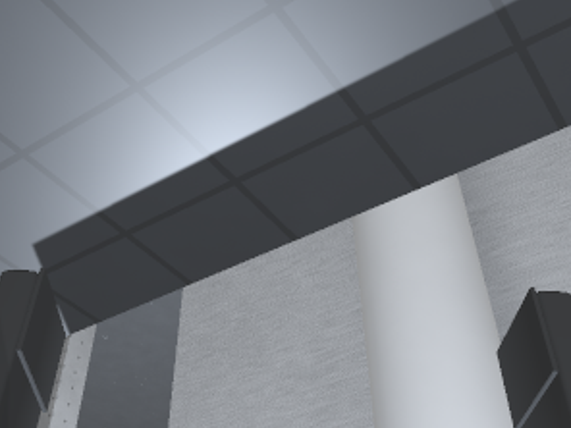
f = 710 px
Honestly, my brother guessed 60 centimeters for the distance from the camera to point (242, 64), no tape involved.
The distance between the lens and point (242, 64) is 23 centimeters.
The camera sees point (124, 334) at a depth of 214 centimeters.
